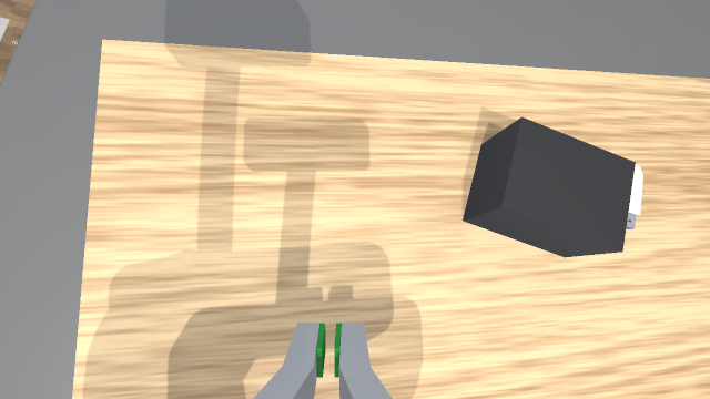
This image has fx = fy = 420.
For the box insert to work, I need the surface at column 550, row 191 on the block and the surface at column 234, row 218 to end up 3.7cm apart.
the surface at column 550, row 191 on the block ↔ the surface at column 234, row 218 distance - 16.3cm.
